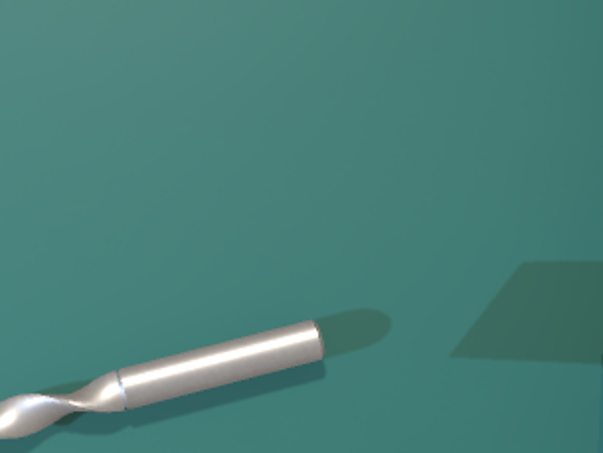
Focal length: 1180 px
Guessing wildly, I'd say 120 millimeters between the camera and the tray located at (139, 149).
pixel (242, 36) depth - 182 millimeters
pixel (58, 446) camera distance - 172 millimeters
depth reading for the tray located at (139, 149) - 178 millimeters
